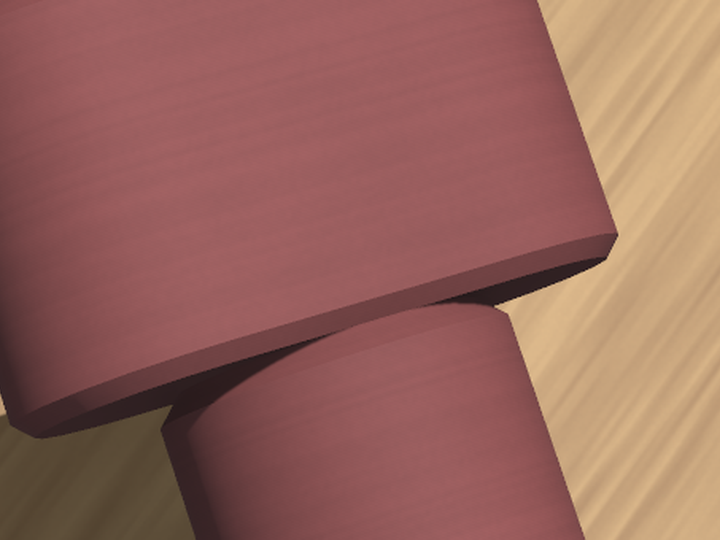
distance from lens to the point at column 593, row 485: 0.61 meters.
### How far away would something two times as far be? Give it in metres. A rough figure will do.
1.22

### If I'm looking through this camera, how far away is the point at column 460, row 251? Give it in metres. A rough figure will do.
0.45

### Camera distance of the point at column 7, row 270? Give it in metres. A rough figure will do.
0.44

